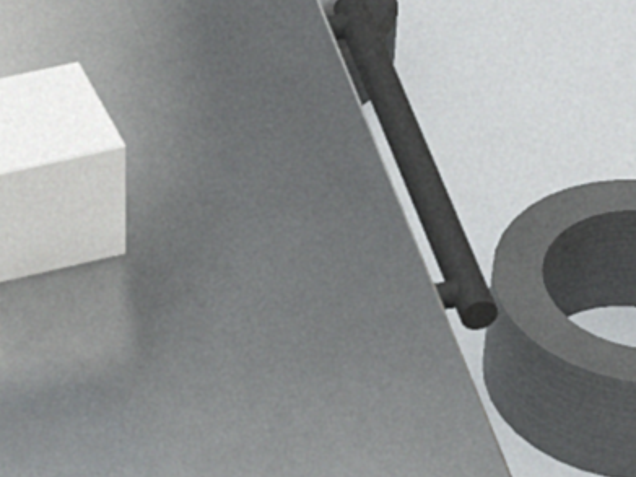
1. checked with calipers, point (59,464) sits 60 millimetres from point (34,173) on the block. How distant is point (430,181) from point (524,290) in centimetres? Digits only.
18.2
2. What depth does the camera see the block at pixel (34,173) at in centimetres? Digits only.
60.4
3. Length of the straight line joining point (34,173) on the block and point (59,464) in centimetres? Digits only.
6
